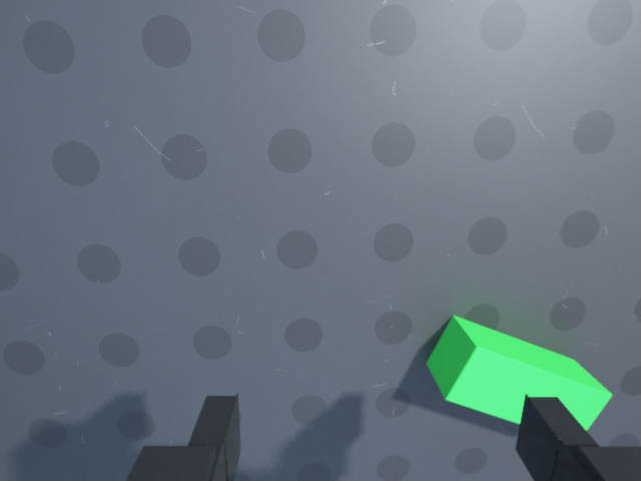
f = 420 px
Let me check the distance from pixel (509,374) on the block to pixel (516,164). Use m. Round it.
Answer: 0.1 m
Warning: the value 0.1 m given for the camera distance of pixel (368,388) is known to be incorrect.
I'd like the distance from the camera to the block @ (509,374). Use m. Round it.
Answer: 0.2 m
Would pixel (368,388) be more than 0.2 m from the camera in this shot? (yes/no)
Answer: yes
